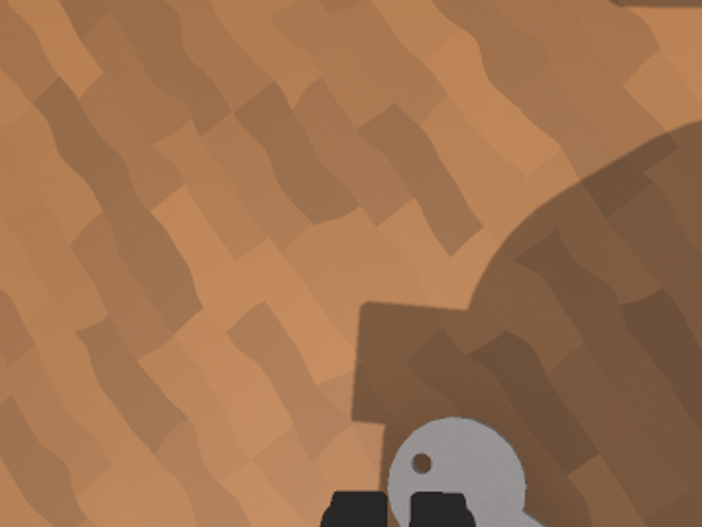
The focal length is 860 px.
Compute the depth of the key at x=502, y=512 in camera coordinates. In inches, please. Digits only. 6.3
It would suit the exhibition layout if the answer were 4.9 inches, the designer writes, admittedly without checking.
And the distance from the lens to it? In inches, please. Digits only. 6.3
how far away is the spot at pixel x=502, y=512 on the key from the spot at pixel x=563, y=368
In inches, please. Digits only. 1.2
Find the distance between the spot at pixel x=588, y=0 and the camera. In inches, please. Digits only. 6.6
